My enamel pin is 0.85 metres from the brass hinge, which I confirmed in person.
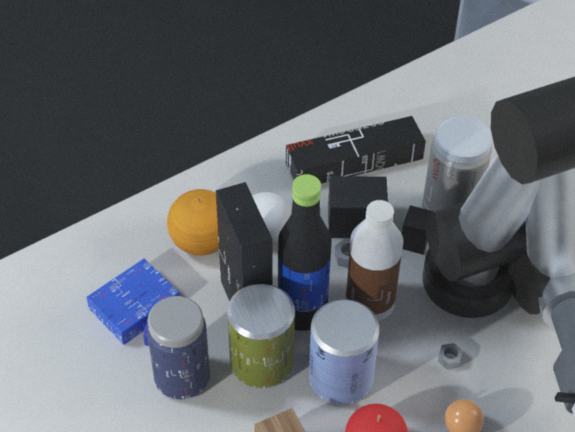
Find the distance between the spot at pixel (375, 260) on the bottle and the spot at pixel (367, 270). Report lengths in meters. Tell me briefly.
I get 0.02 metres.
